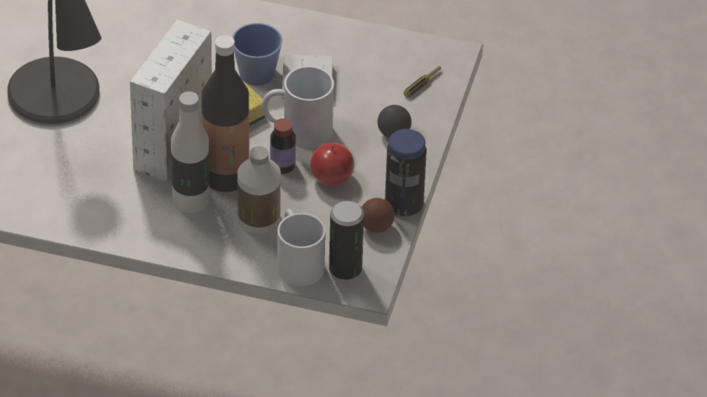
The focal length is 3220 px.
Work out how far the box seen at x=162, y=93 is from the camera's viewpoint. 511 centimetres.
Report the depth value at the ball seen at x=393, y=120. 529 centimetres.
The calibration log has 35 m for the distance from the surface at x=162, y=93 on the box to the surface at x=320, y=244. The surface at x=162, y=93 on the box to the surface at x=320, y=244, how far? I think there's been a mix-up: it looks like 35 centimetres, not 35 m.
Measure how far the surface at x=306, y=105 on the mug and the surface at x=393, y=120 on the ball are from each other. 15 centimetres.
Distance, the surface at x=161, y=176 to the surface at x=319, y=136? 27 centimetres.
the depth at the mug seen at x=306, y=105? 524 centimetres.
